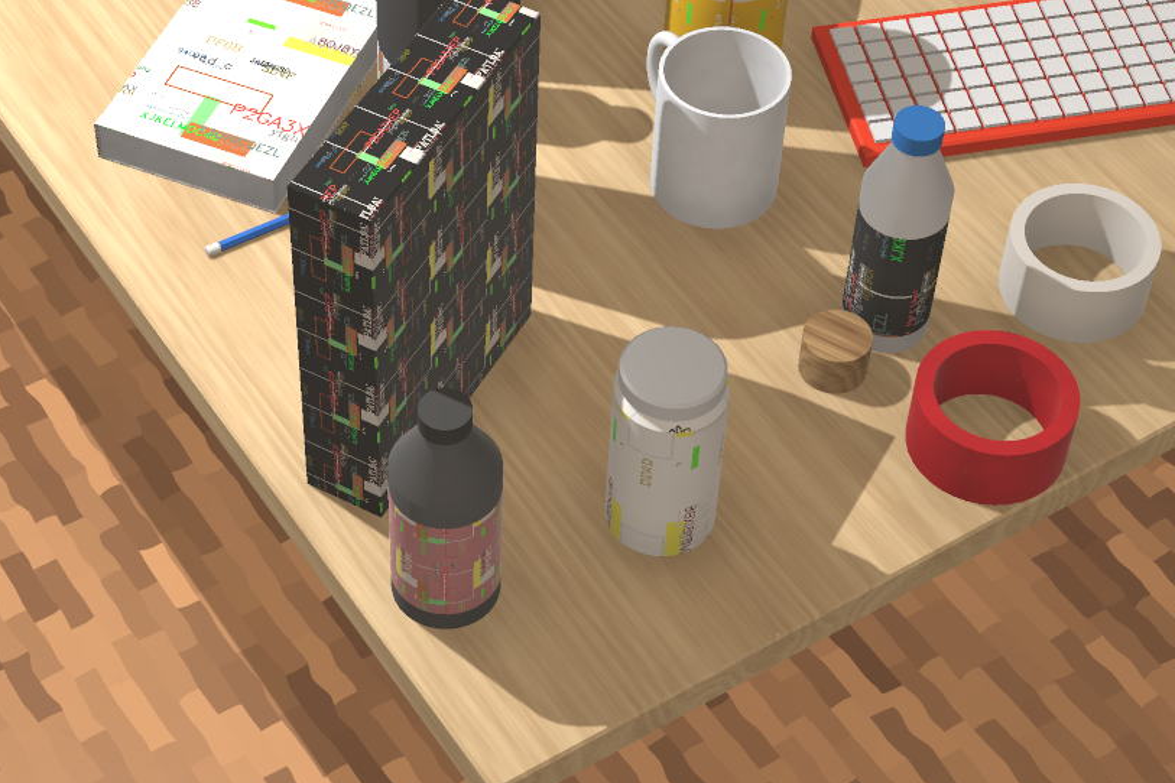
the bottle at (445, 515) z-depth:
1.5 m.
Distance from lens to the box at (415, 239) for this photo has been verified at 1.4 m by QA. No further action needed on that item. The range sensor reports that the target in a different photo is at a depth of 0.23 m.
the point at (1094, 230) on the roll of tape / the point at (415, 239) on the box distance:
0.5 m.
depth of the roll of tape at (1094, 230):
1.6 m.
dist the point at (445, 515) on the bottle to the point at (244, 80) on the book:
0.4 m.
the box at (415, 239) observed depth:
1.4 m.
